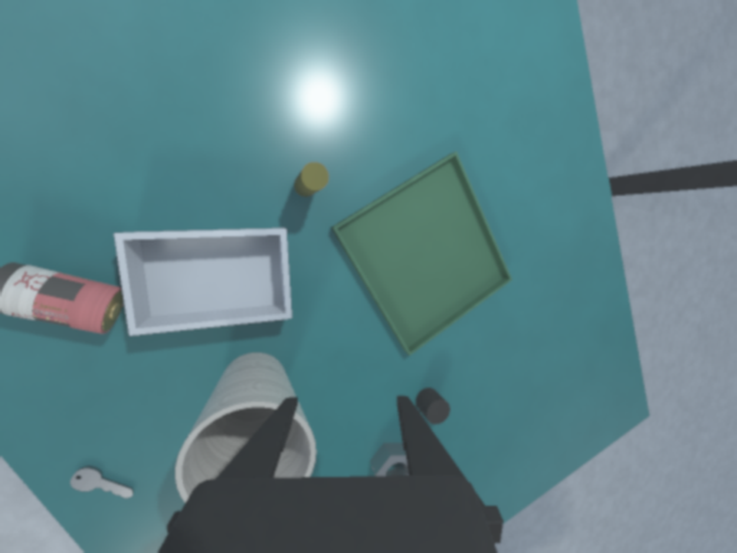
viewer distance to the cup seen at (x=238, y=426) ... 25.8 centimeters
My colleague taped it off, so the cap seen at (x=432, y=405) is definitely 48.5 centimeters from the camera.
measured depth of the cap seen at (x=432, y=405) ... 48.5 centimeters
